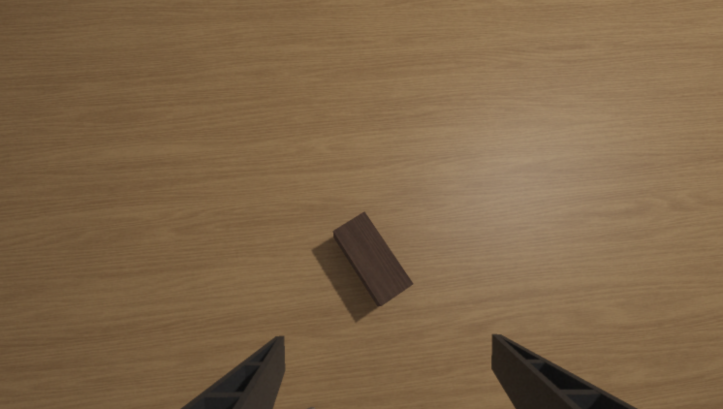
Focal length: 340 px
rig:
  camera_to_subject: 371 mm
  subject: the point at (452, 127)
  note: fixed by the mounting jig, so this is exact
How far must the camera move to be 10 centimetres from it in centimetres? 27.1 centimetres
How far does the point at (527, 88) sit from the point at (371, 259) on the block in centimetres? 27.3 centimetres
